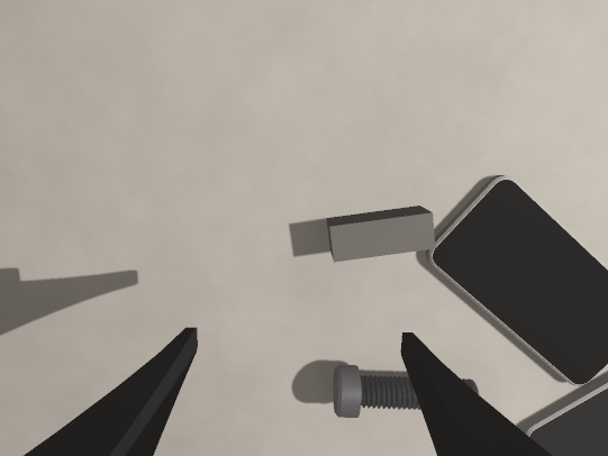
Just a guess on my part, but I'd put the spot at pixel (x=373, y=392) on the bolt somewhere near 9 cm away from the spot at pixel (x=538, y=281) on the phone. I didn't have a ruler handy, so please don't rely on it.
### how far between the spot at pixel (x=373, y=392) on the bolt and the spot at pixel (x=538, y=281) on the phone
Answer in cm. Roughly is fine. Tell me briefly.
Somewhere around 12 cm.

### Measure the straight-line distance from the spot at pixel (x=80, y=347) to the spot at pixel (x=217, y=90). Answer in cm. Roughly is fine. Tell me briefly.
About 19 cm, straight-line.

